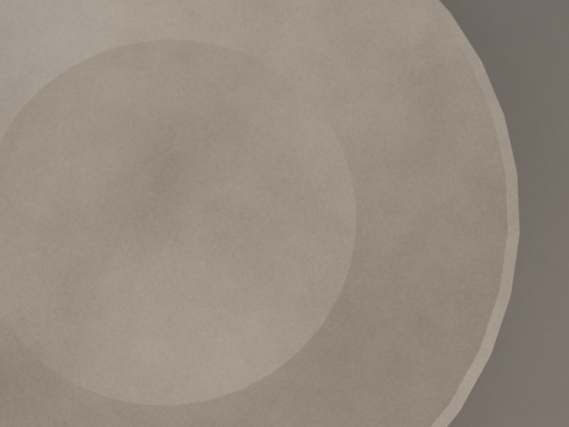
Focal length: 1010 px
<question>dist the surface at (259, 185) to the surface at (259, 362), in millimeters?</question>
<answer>The direct distance between the surface at (259, 185) and the surface at (259, 362) works out to 49mm.</answer>
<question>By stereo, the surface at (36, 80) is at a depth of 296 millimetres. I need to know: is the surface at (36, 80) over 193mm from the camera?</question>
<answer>yes</answer>
